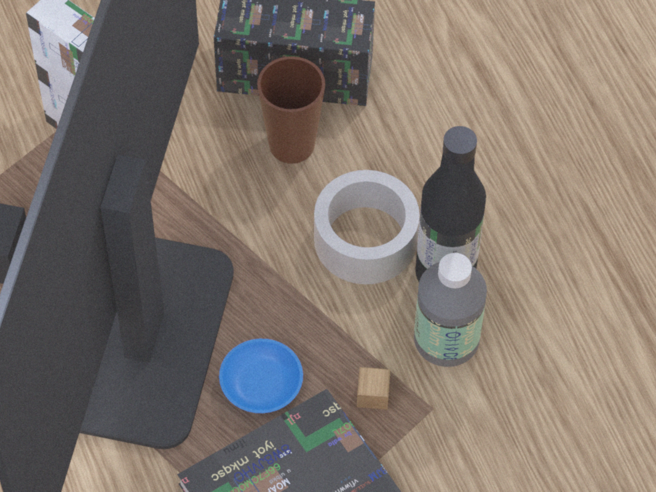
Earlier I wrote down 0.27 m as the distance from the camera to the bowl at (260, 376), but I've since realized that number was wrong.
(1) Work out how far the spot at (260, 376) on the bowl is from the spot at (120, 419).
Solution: 0.14 m
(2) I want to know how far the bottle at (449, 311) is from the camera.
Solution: 1.93 m
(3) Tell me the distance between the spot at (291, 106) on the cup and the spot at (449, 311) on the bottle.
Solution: 0.32 m
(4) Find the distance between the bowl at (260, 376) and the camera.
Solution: 2 m
